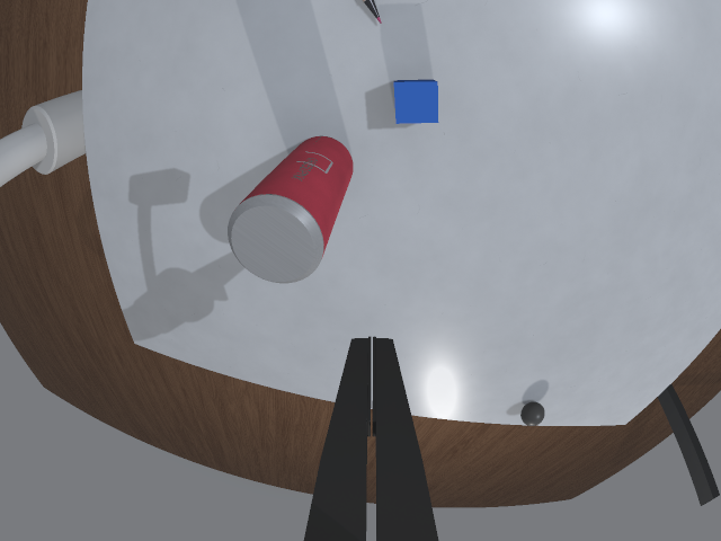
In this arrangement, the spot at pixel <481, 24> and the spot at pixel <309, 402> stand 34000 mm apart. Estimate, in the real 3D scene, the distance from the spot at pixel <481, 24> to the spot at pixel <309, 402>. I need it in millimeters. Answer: 34000 mm can't be right. It looks like about 2328 mm.
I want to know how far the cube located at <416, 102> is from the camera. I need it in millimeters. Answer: Estimated at 207 mm.
